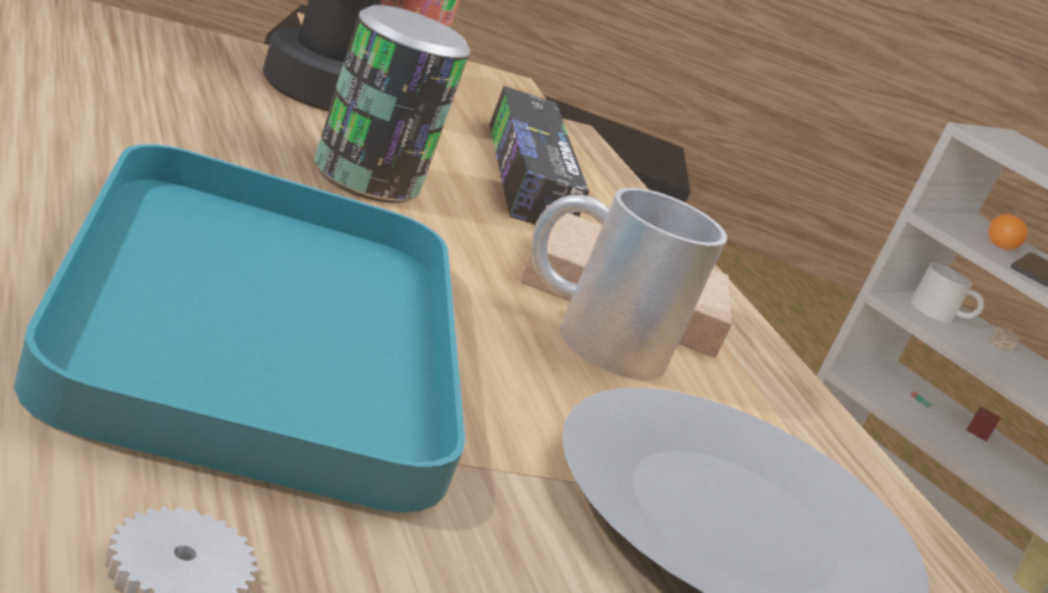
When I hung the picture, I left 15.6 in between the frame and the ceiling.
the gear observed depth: 18.6 in
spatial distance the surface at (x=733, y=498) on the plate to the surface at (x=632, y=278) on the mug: 5.4 in
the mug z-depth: 28.4 in
